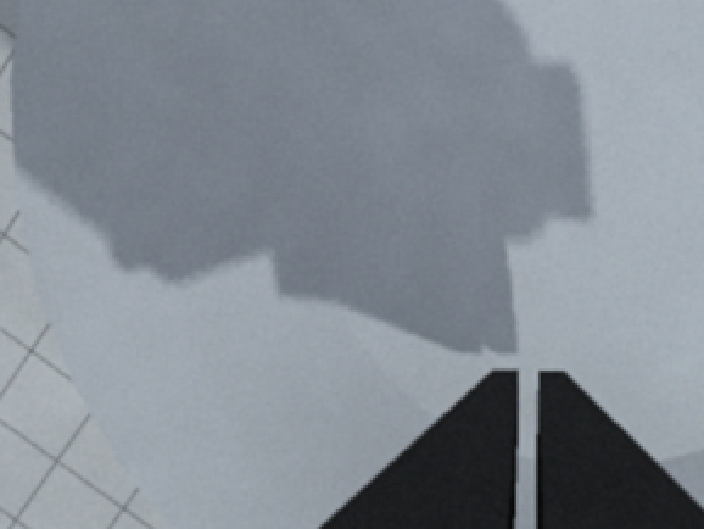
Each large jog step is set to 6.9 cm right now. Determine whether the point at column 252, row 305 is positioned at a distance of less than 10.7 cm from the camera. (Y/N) N.
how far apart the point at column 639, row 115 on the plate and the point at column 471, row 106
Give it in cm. Looks like 3.5 cm.
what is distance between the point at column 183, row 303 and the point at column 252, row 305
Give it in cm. approx 1.2 cm
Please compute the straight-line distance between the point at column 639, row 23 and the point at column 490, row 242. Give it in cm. Estimated: 5.3 cm.
